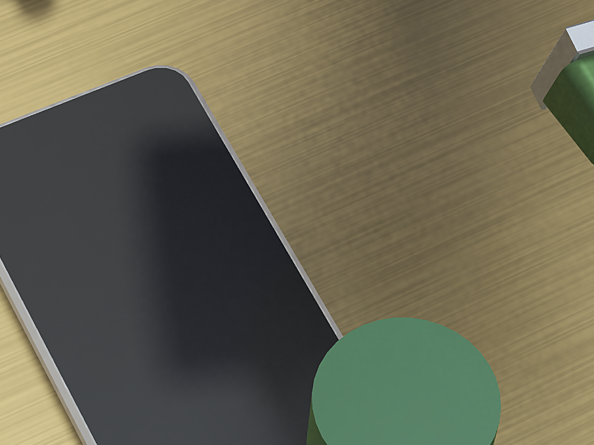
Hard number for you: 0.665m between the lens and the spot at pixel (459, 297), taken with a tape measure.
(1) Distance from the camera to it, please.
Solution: 0.665m
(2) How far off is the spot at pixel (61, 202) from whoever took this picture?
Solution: ~0.665m
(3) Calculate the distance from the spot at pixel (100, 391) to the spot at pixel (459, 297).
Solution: ~0.1m
